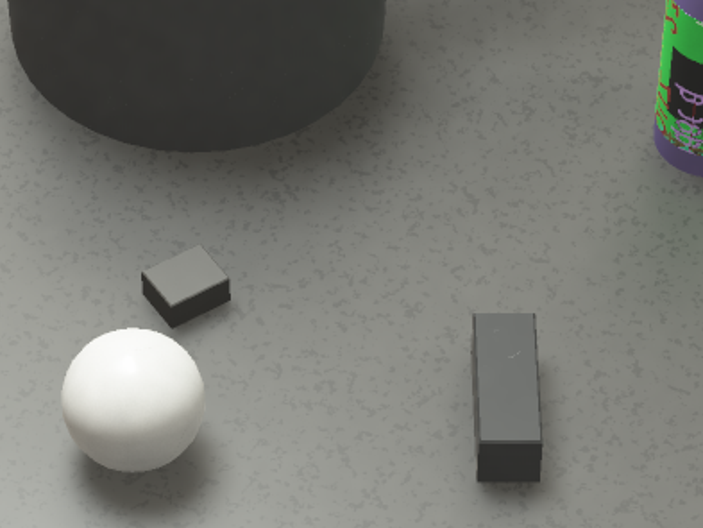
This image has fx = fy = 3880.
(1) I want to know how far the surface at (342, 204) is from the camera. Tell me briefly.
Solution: About 6.3 feet from the camera.
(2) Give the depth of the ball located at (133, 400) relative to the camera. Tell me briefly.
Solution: Close to 5.8 feet.
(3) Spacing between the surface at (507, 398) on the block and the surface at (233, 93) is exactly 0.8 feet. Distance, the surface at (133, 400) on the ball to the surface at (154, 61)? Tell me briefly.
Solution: Straight line: 0.7 feet.
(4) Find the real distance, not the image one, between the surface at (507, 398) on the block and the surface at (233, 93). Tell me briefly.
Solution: I get 0.8 feet.
